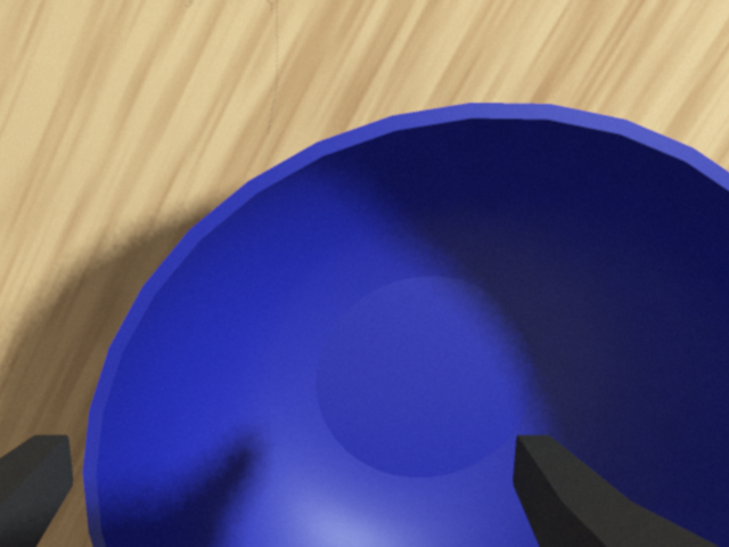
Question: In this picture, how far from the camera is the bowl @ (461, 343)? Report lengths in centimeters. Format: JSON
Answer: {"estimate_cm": 21.2}

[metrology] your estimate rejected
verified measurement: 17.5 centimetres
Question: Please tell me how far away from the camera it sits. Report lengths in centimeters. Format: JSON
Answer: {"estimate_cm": 17.5}

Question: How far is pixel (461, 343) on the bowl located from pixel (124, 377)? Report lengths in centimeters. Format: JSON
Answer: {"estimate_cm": 9}

